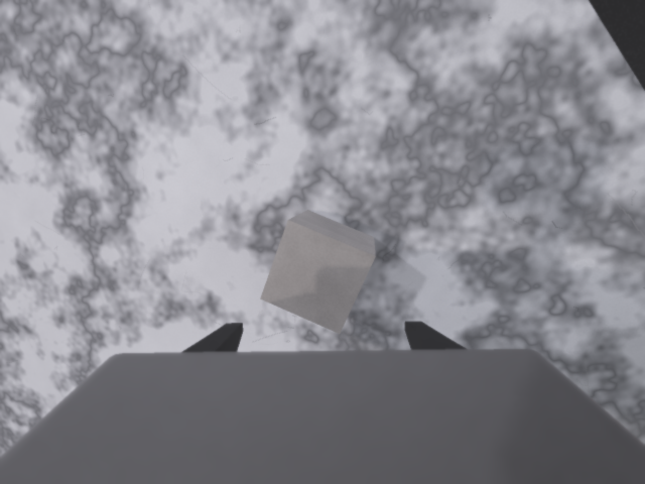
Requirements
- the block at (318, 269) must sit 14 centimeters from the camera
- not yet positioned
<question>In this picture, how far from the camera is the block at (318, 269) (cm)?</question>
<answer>13.2</answer>
